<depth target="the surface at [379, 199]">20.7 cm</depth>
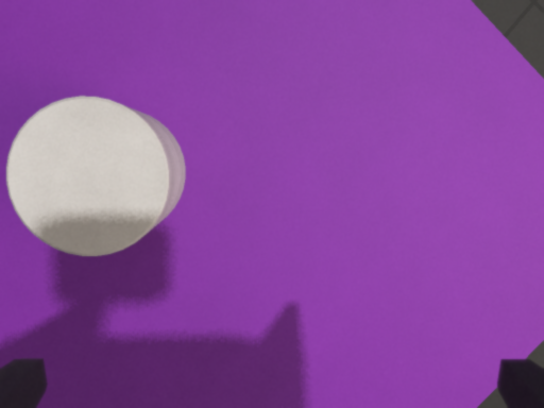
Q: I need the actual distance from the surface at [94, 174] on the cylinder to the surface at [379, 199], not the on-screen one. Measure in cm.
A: 11.1 cm
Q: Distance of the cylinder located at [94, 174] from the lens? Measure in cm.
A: 15.4 cm
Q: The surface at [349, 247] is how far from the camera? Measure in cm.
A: 20.8 cm
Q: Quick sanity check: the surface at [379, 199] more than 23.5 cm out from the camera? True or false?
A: False
